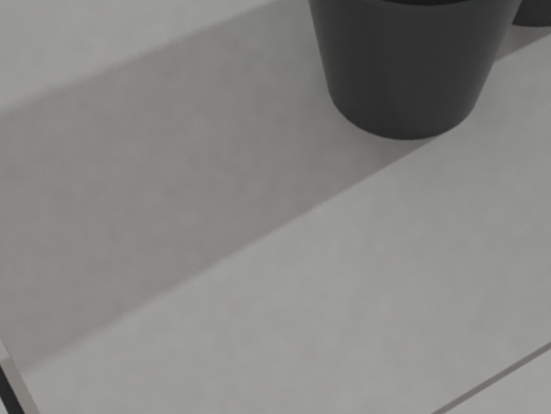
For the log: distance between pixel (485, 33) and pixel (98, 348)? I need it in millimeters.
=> 165
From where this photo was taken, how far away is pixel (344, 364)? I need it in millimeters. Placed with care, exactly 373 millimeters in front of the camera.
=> 373
